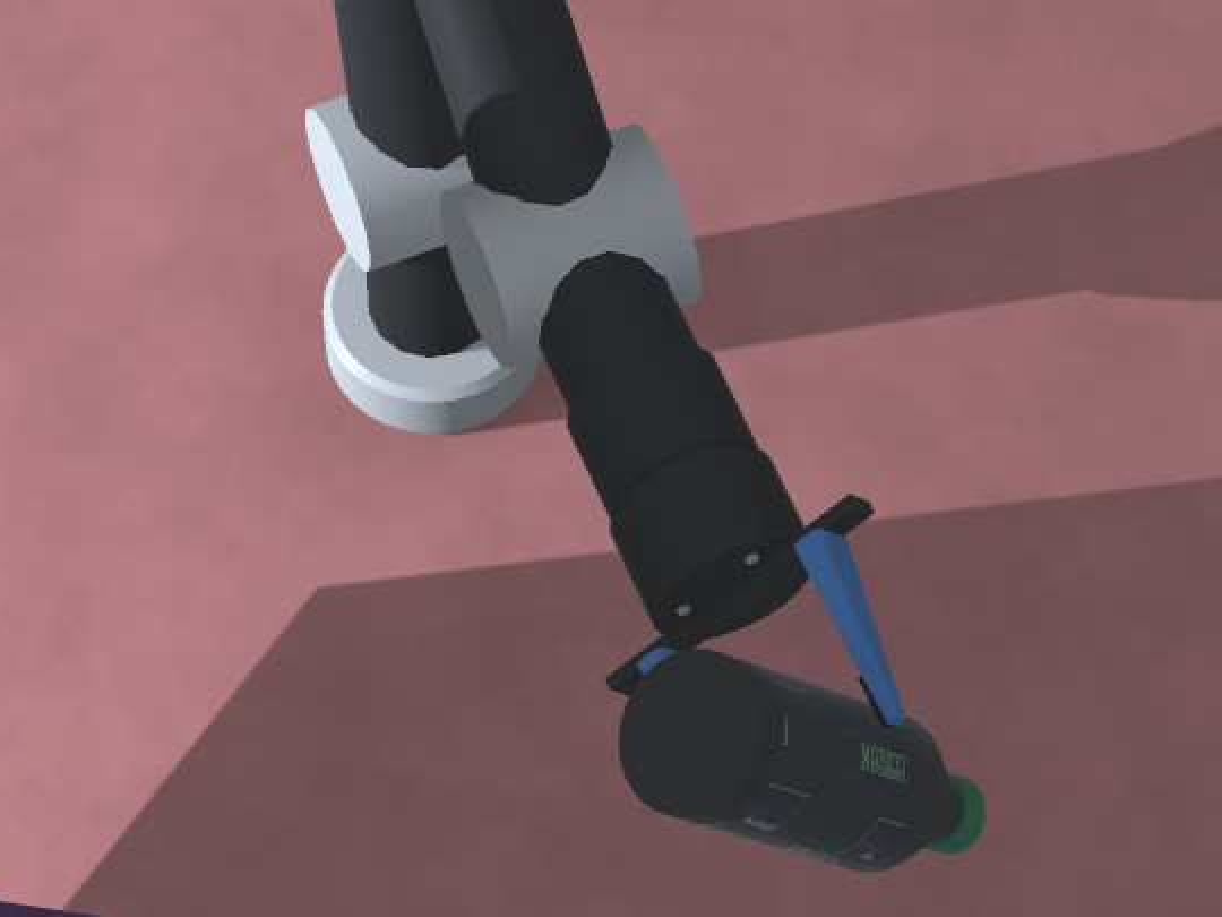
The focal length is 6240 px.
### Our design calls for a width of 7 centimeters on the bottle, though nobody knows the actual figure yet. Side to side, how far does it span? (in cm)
6 centimeters

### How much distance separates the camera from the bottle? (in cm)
222 centimeters

